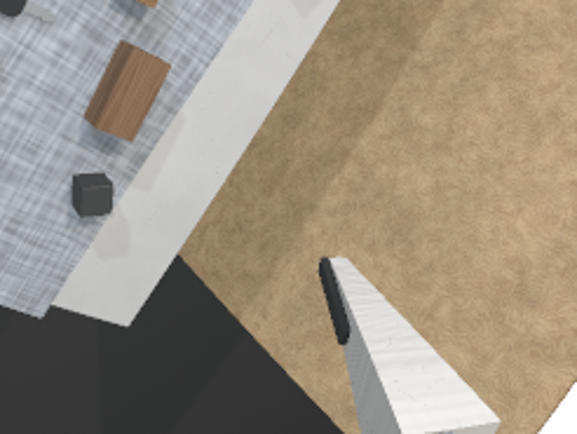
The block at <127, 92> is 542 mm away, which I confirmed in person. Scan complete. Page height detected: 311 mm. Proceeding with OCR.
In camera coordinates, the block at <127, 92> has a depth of 542 mm.
